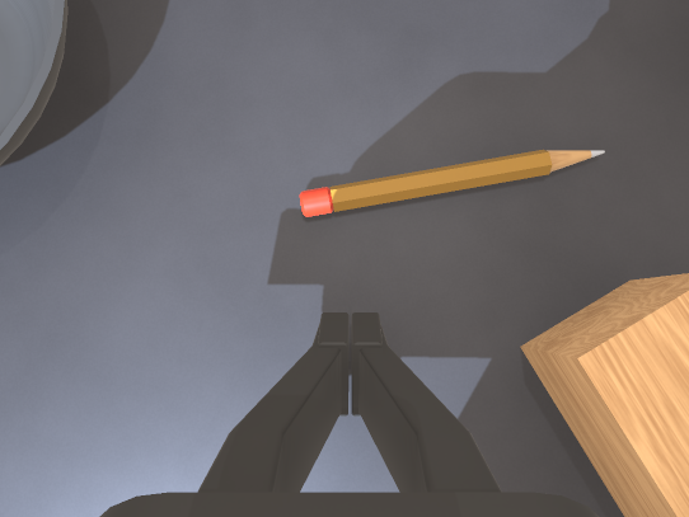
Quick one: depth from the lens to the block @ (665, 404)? 12.4 centimeters
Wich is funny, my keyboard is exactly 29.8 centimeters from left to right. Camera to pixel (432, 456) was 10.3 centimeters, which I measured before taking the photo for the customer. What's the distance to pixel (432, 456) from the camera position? 10.3 centimeters
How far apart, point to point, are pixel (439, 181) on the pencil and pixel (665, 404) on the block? 9.2 centimeters
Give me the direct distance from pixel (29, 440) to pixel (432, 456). 14.5 centimeters
